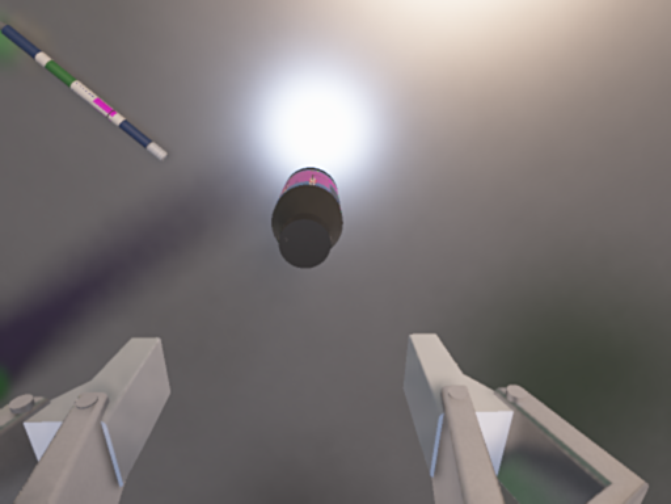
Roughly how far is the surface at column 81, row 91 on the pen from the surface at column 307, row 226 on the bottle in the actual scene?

approx. 22.7 cm

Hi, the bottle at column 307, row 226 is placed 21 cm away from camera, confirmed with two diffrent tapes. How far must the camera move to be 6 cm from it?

15 cm

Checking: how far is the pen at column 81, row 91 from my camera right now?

approx. 29.1 cm

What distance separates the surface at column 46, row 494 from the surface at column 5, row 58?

approx. 35.5 cm

